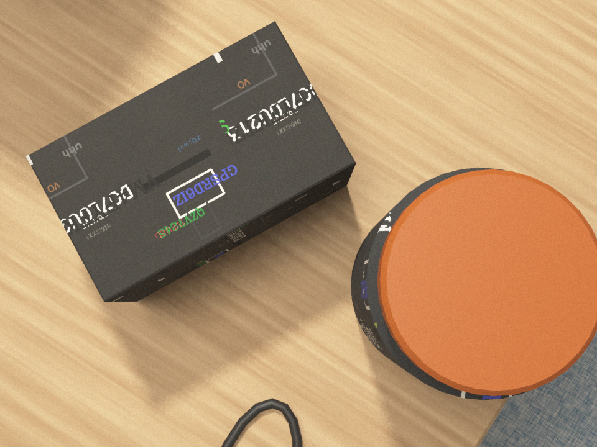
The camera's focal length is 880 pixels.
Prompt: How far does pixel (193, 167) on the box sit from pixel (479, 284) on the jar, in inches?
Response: 5 inches

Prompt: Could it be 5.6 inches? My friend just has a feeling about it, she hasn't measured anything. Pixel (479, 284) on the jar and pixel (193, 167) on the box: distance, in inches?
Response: 5 inches

